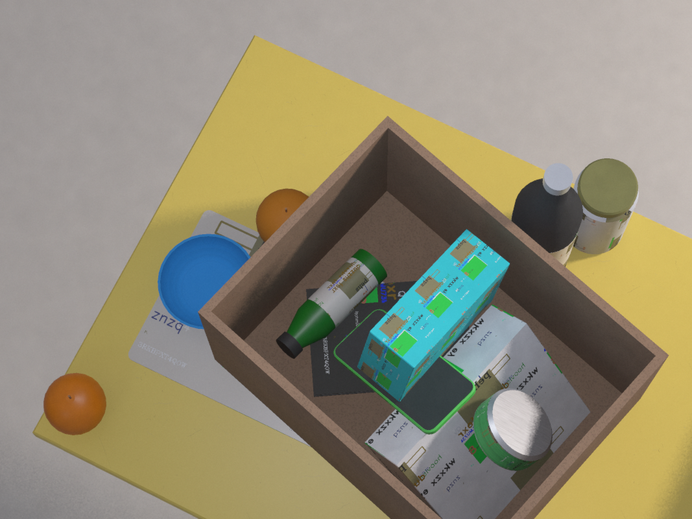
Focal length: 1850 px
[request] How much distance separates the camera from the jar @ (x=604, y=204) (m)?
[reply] 2.07m.
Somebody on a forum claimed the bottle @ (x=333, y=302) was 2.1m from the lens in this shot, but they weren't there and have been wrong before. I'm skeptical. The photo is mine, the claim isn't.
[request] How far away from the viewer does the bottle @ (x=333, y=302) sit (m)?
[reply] 2.09m.
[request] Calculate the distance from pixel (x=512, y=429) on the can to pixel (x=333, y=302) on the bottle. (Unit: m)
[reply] 0.26m.
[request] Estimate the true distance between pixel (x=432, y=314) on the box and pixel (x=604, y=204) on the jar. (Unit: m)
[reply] 0.27m.
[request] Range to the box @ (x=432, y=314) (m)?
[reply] 1.94m.
